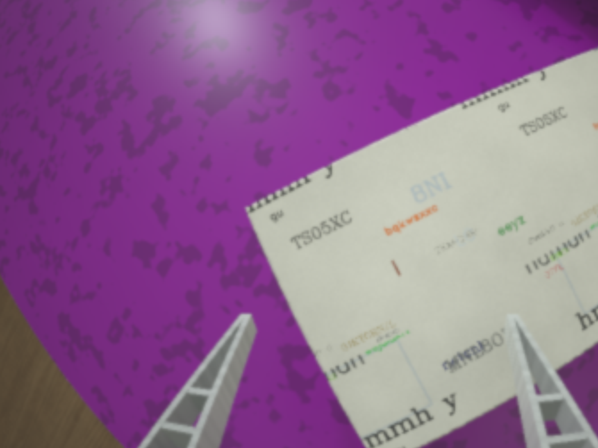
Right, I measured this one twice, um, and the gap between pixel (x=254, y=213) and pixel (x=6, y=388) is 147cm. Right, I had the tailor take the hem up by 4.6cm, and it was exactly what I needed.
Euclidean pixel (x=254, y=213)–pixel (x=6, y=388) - 147cm
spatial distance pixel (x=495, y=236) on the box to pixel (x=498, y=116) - 3.2cm
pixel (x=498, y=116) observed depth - 9.5cm
